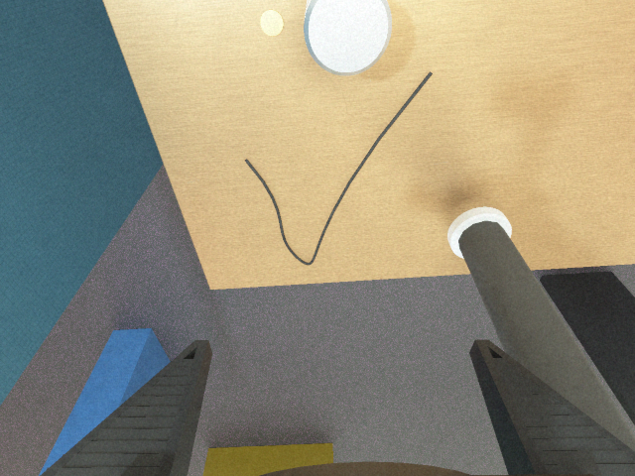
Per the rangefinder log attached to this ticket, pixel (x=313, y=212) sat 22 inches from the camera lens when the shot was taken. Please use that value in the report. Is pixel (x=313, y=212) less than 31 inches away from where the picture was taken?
yes
